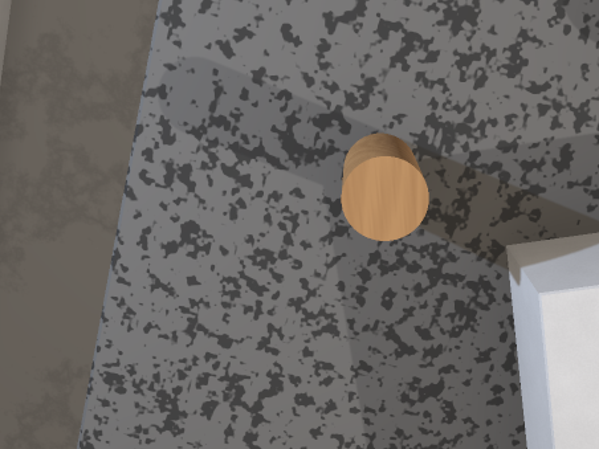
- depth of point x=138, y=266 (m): 0.335
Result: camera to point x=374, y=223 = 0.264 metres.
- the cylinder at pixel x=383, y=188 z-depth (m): 0.26
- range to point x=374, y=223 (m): 0.264
